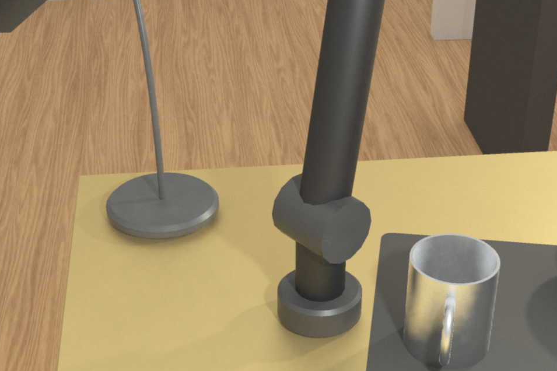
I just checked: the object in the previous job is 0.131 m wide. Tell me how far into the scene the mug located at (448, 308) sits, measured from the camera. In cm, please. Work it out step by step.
Actual size ≈ 8.5 cm
Opposite edges: (406, 297), (494, 304)
Size in pixels = sqrt((494 - 406)^2 + (304 - 297)^2) = 88 px
Focal length ≈ 1020 px
Depth = focal length * actual size / size in pixels = 1020 * 8.5 / 88 = 98.5 cm
